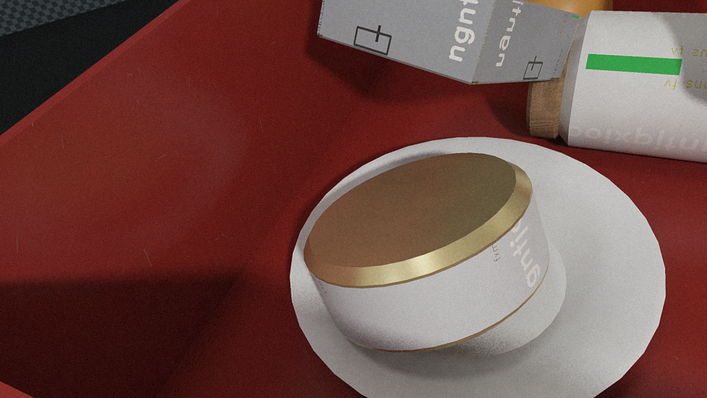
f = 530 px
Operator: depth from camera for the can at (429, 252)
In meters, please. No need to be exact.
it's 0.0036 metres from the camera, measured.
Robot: Roughly 0.16 metres. The 0.0036 metres figure must have the wrong number or unit.
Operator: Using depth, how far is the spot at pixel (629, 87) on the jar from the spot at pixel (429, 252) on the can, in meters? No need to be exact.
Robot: 0.13 metres
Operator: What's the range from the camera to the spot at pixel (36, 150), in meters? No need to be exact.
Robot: 0.15 metres
